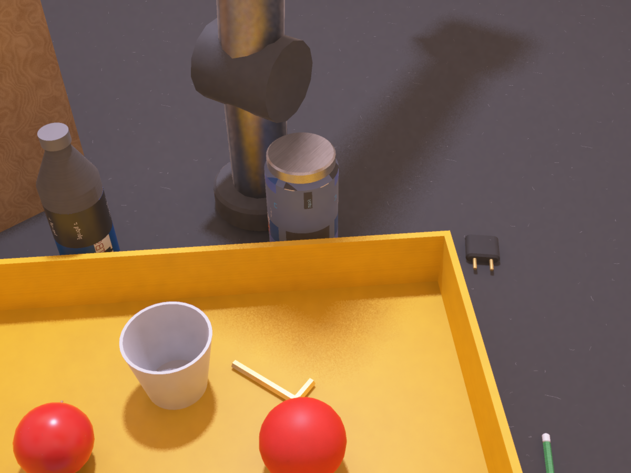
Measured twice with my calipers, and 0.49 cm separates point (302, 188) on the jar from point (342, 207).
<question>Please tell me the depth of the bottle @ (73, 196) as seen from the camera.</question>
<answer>77 cm</answer>
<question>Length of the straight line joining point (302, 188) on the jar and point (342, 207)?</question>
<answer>That 0.49 cm doesn't fit this picture. I'd estimate 17.8 cm.</answer>
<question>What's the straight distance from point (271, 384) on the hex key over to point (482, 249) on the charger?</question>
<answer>30.2 cm</answer>
